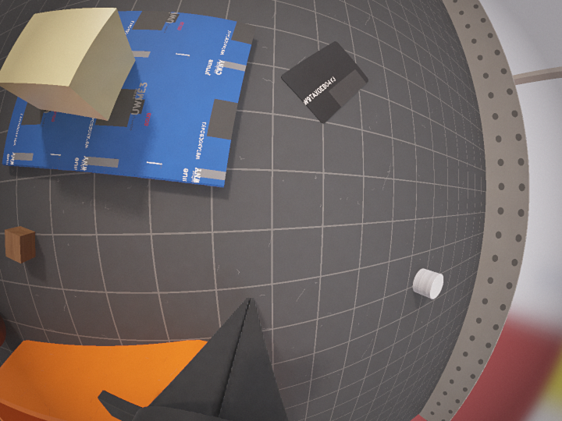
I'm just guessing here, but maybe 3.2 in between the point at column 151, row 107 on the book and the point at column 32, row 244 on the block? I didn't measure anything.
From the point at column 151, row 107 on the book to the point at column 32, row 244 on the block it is 5.7 in.
